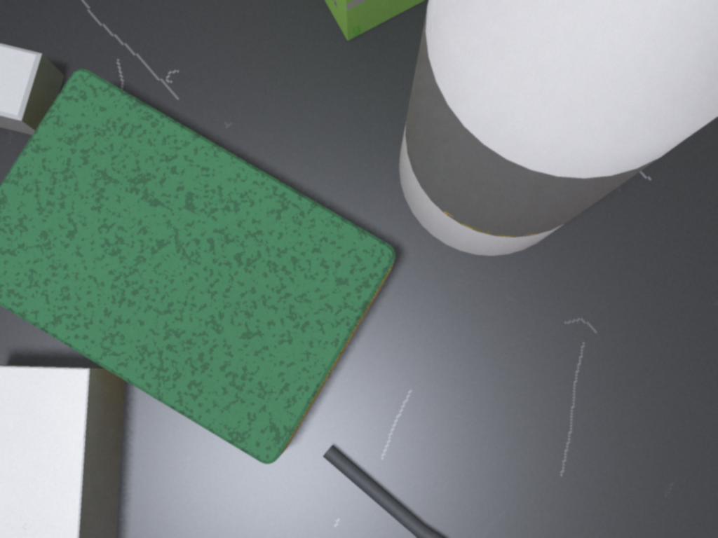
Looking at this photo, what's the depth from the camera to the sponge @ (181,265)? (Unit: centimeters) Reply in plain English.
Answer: The depth at the sponge @ (181,265) is 24.6 centimetres.
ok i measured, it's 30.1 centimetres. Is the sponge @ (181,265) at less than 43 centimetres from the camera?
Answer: Yes.
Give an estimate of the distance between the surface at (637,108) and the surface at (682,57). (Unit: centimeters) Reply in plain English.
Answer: The 3D distance between the surface at (637,108) and the surface at (682,57) comes to 1.5 centimetres.
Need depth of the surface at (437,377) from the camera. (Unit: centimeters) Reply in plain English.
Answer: Relative to the camera, the surface at (437,377) sits at a depth of 33.5 centimetres.
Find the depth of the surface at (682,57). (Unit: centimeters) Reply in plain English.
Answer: Relative to the camera, the surface at (682,57) sits at a depth of 14.8 centimetres.
